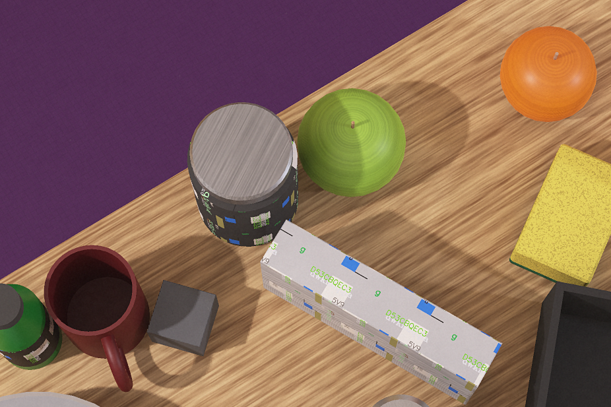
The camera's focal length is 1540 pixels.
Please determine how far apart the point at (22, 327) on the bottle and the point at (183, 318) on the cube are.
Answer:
12.6 cm or so.
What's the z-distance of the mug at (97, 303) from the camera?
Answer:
Looks like 118.4 cm.
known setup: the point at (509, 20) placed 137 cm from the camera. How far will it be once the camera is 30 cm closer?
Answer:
That comes to 107 cm.
